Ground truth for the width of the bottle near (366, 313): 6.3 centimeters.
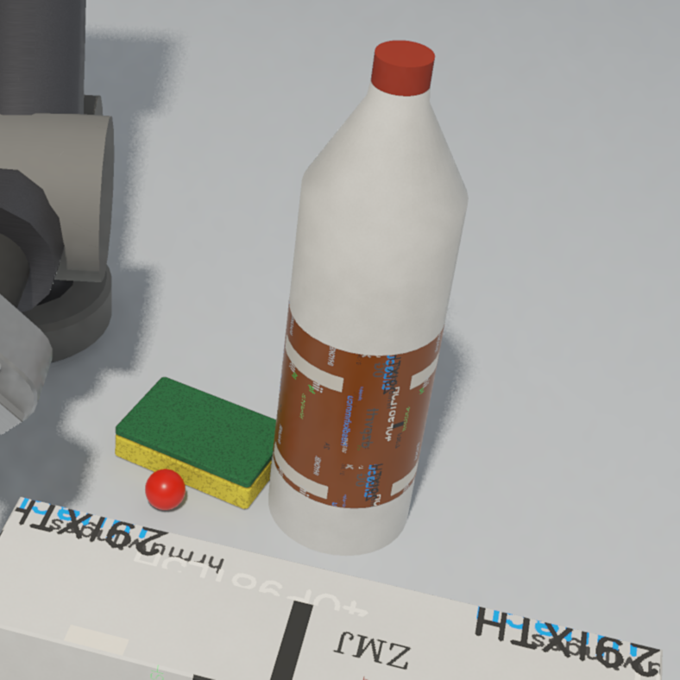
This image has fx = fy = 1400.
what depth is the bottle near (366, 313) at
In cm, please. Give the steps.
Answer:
True size ≈ 6.3 cm (given)
Edge pixels: (291, 282), (446, 312)
Size in the image = √((446 − 291)² + (312 − 282)²) = 158 px
Depth = focal length × true size ÷ size in the image = 1400 × 6.3 ÷ 158 = 55.8 cm
